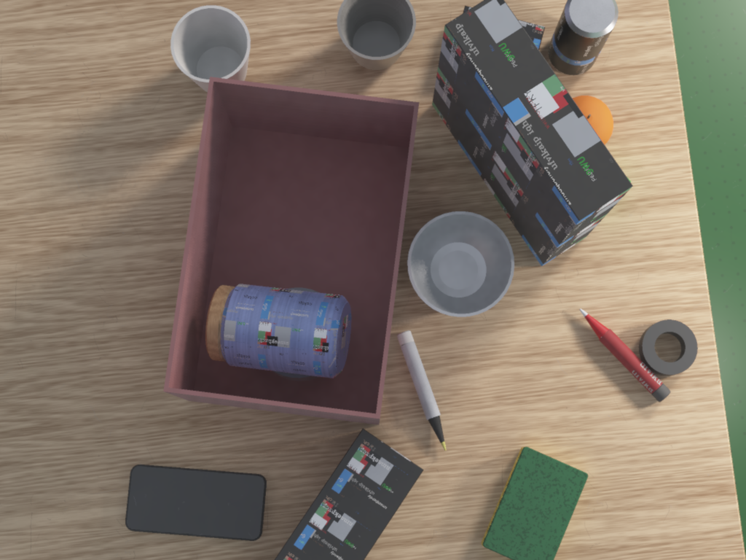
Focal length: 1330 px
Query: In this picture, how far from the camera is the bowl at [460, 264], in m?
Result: 1.4 meters
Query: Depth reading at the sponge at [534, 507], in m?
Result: 1.34 meters
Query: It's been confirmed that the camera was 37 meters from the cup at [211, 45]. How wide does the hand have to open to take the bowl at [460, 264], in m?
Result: 0.11 meters
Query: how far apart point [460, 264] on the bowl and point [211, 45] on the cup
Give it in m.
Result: 0.36 meters
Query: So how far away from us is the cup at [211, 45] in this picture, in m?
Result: It looks closer to 1.43 meters, so I'd double-check that 37 meters.
